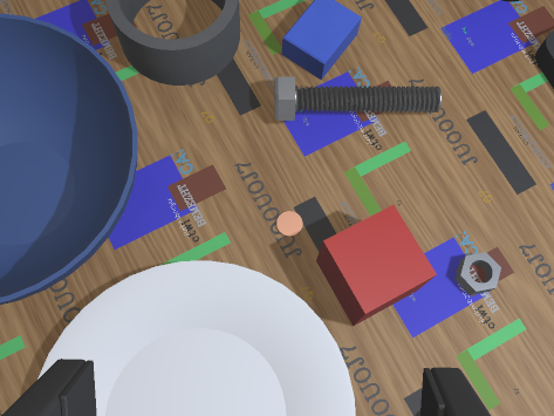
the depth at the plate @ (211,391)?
41 cm.
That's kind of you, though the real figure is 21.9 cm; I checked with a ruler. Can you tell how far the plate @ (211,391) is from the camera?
21.9 cm.
